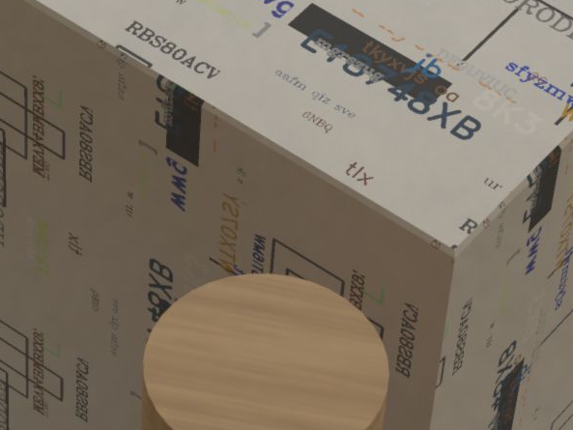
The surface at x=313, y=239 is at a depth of 53 centimeters.
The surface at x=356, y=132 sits 53 centimeters from the camera.
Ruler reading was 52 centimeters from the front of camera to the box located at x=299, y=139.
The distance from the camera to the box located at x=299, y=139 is 52 centimeters.
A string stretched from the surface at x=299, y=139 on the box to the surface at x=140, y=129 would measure 3 centimeters.
